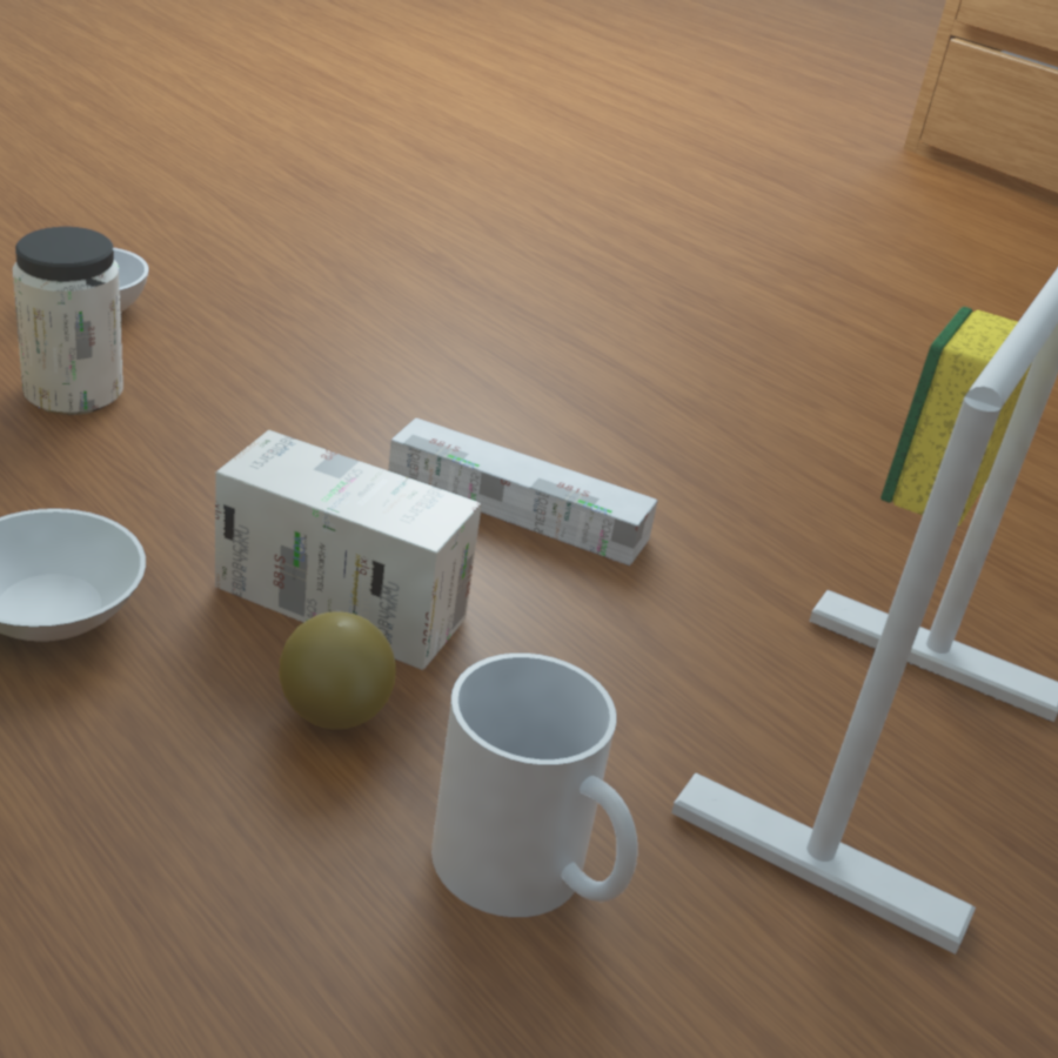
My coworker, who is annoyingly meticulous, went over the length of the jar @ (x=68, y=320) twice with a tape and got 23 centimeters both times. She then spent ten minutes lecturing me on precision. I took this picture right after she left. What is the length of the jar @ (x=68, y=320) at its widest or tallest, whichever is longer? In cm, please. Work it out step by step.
Physical size = 23.0 cm (from the question)
Answer: 23.0 cm
